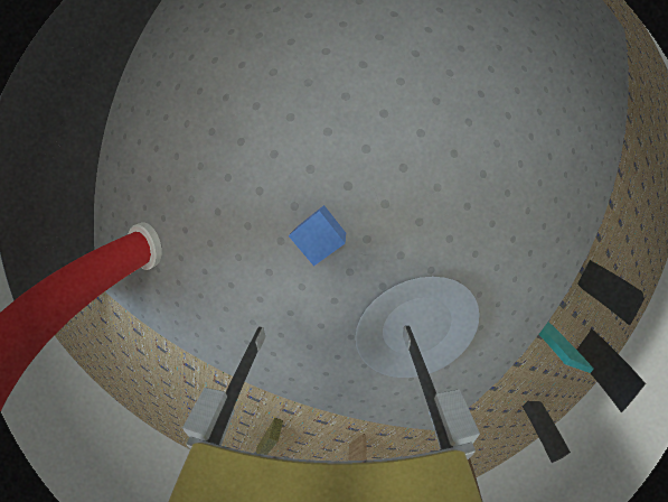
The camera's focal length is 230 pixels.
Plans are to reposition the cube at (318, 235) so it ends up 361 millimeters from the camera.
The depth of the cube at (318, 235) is 278 millimeters.
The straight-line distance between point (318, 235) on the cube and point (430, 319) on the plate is 238 millimeters.
